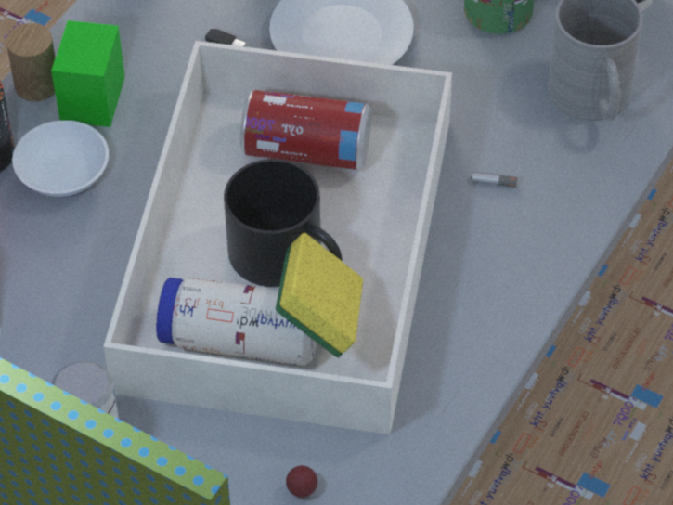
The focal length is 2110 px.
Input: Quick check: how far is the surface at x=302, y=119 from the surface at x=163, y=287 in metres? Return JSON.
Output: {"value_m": 0.24}
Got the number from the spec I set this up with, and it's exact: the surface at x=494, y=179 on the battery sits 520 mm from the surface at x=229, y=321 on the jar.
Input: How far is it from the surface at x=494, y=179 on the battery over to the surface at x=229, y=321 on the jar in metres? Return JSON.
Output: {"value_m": 0.52}
